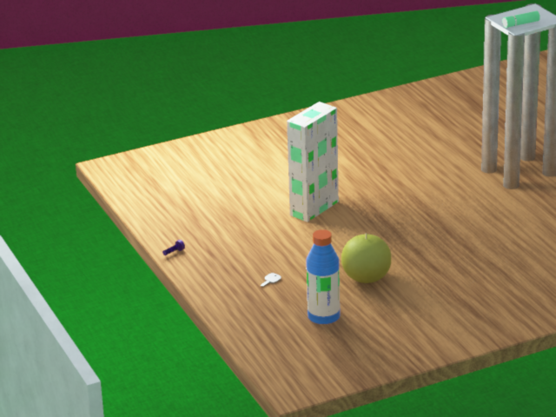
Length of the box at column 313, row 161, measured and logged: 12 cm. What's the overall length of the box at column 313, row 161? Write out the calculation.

Real size = 12.0 cm (as stated)
Answer: 12.0 cm
